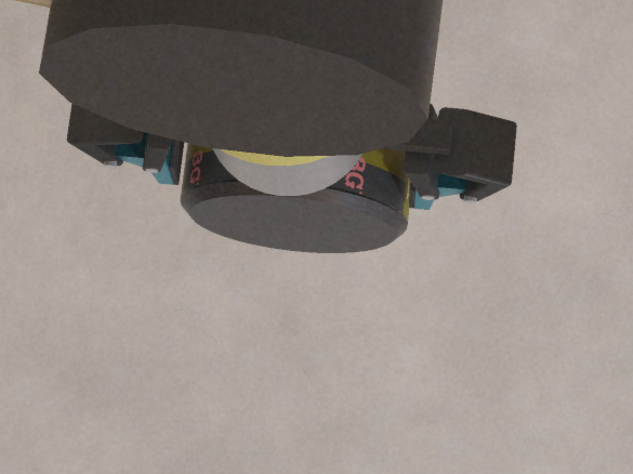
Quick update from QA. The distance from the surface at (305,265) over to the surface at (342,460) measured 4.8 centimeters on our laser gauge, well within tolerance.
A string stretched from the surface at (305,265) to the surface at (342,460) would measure 4.8 centimeters.
